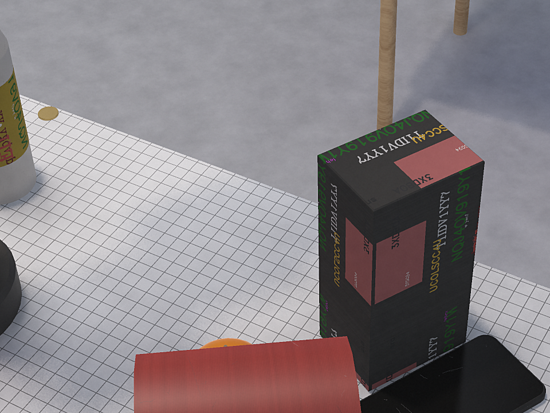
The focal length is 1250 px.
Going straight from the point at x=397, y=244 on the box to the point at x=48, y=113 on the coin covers 17.7 inches.
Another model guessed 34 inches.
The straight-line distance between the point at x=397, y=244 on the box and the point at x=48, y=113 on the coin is 17.7 inches.
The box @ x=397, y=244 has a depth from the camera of 31.7 inches.
